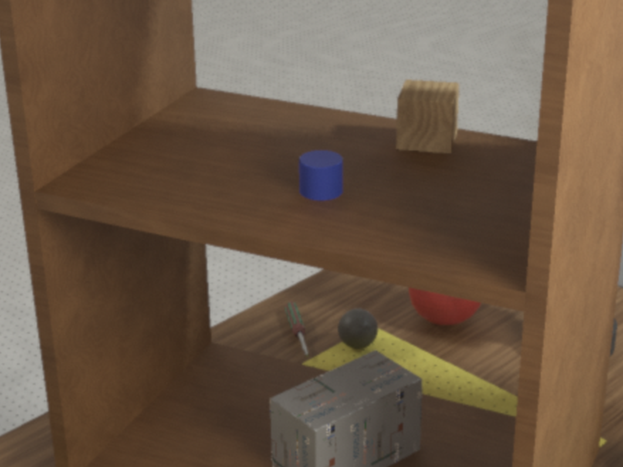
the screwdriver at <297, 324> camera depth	136.4 cm.
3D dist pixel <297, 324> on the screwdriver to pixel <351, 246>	46.6 cm.
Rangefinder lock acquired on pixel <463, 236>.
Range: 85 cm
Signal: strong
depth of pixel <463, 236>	85 cm.
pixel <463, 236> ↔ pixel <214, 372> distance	40.6 cm.
